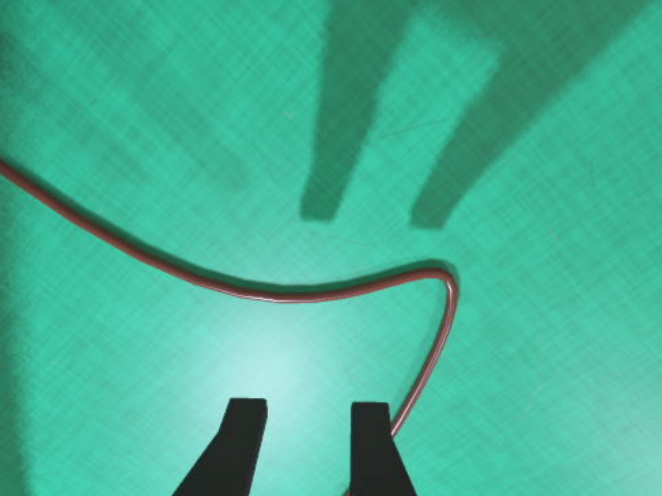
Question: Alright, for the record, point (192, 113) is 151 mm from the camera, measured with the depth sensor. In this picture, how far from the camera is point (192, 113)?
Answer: 151 mm

